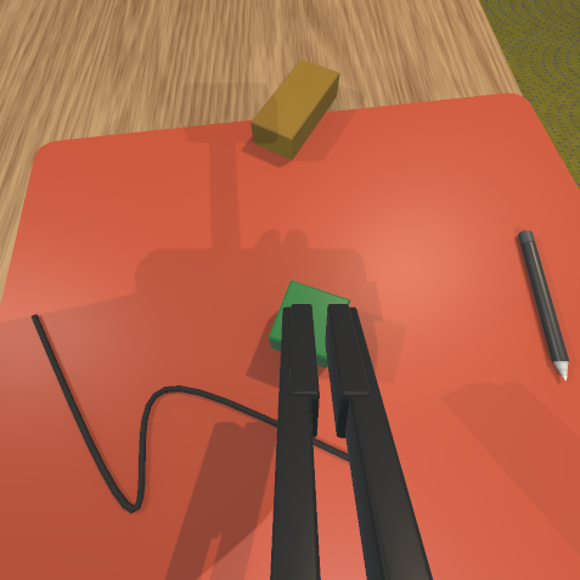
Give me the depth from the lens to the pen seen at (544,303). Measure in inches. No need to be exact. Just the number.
8
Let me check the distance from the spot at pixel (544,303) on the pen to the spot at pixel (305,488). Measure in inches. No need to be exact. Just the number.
8
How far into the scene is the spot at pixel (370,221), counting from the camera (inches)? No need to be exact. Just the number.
9
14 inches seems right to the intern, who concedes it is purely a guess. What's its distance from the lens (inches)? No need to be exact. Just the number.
9
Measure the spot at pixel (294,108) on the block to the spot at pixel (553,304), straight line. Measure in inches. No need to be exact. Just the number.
9
